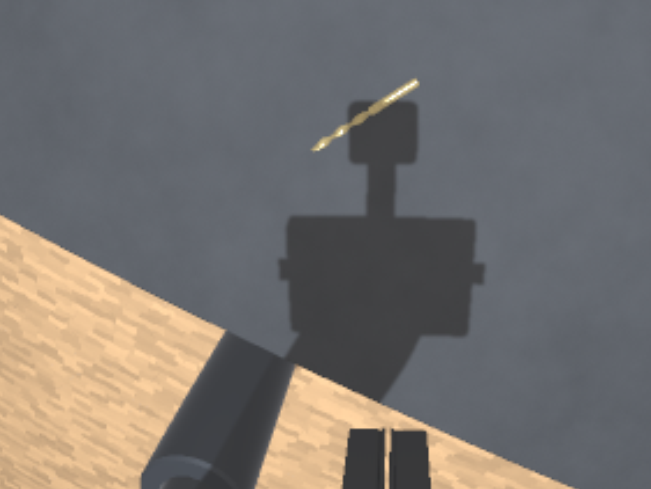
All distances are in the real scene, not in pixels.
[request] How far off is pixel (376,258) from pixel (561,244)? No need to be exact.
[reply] Around 5 inches.
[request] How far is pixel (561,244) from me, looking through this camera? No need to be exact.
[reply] Around 13 inches.
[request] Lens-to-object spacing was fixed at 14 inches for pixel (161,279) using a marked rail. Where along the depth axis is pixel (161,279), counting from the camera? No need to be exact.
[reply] 14 inches.
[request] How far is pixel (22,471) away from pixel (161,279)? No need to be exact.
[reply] Around 49 inches.
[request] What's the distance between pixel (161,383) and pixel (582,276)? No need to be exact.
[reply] Around 38 inches.
